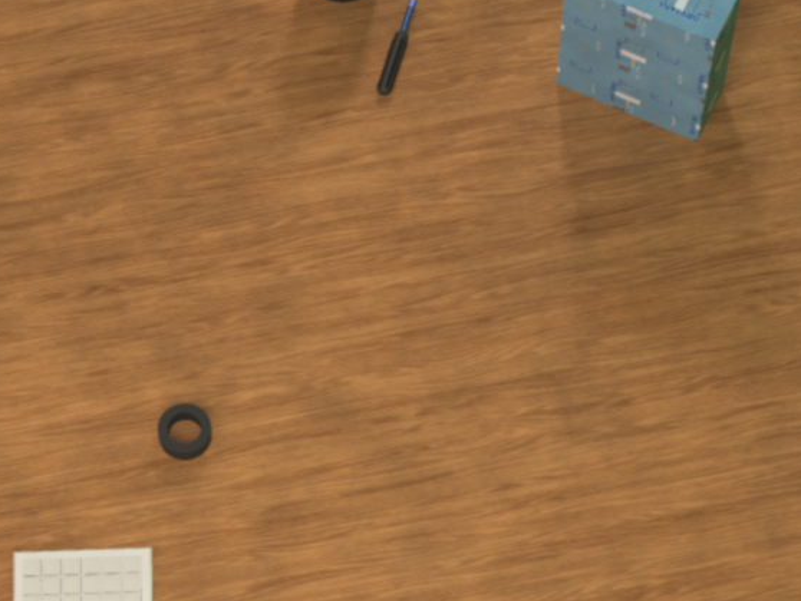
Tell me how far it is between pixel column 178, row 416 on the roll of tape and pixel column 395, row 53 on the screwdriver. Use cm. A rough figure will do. Just about 44 cm.
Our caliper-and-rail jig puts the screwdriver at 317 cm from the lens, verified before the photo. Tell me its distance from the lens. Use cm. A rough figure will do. No need to estimate: it's 317 cm.
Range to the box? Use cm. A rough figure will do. That's 300 cm.
